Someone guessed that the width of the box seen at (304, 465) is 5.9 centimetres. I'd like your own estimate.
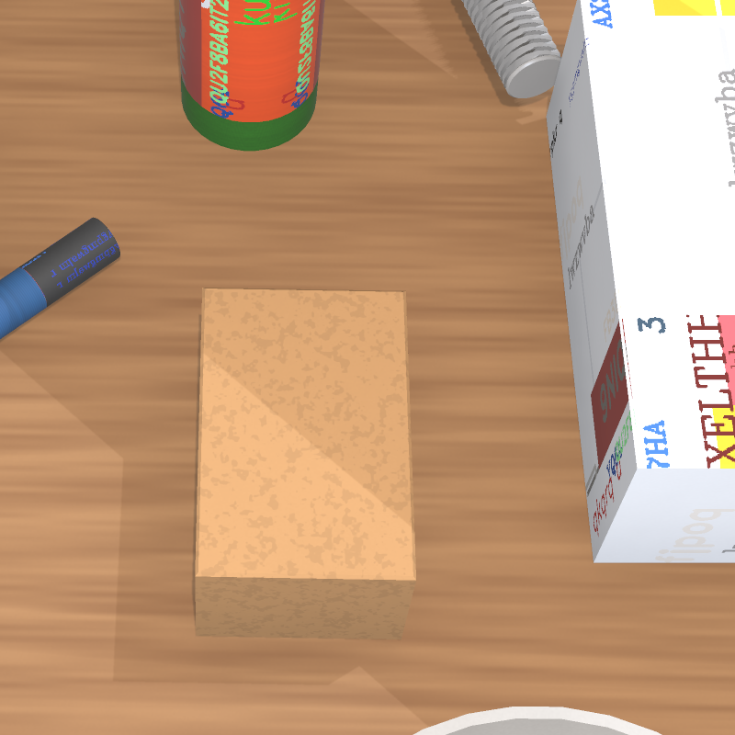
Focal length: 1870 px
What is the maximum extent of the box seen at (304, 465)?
9.3 centimetres.
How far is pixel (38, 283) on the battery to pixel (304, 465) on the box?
10.8 centimetres.
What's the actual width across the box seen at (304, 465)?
5.5 centimetres.
